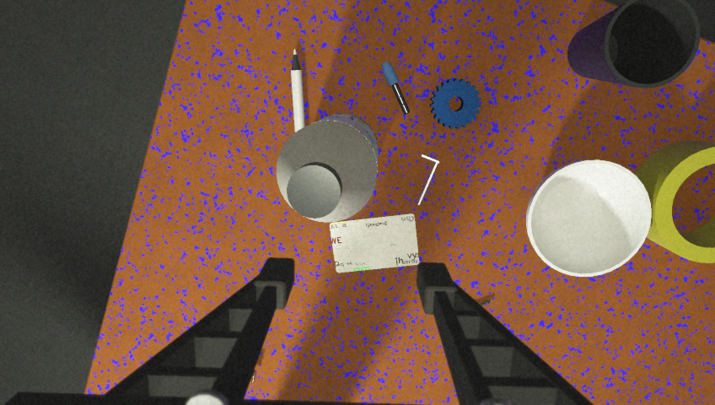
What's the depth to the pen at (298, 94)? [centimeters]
Approximately 45.7 centimeters.
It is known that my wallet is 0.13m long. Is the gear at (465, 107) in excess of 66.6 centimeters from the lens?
Nope.
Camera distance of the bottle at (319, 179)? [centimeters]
Approximately 26.8 centimeters.
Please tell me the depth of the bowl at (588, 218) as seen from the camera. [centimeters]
Approximately 47.6 centimeters.
